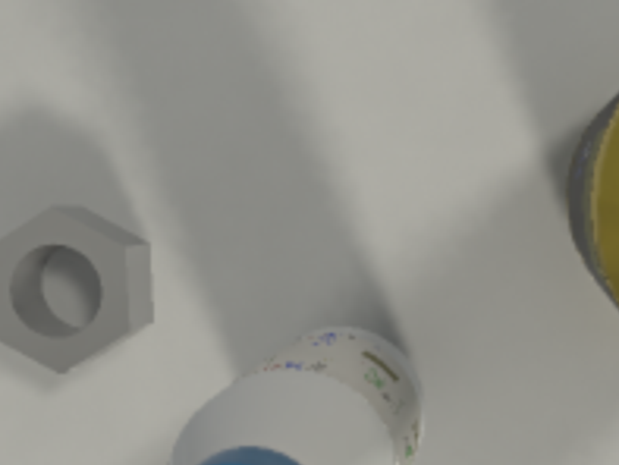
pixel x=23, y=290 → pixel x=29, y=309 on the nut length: 0.5 centimeters.
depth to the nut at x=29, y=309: 32.1 centimeters.
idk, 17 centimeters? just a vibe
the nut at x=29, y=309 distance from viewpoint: 32.1 centimeters.
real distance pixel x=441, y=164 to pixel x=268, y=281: 5.8 centimeters.
